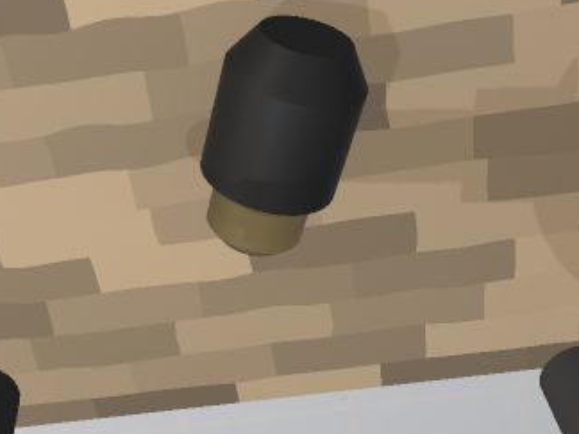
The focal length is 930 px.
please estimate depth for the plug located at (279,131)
155mm
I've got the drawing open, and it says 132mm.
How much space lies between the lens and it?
132mm
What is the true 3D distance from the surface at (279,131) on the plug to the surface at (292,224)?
20mm
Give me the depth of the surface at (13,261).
168mm
